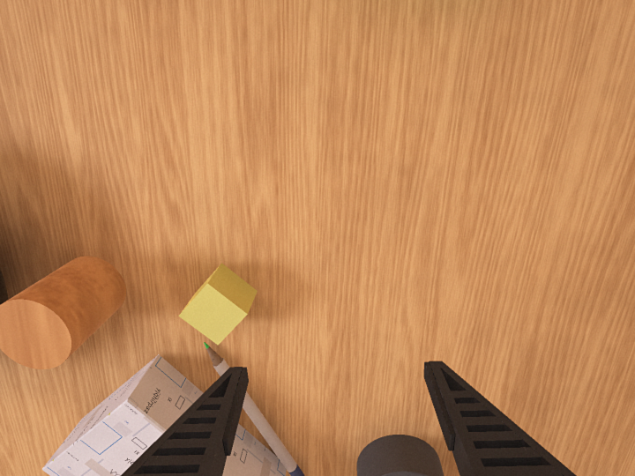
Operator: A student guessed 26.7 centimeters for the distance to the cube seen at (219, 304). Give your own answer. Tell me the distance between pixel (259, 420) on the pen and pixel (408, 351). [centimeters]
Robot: Roughly 10 centimetres in a straight line.
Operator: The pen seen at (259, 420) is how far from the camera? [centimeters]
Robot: Its depth is about 24.5 centimetres.
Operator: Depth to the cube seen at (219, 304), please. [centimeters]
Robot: Maybe 19.8 centimetres.
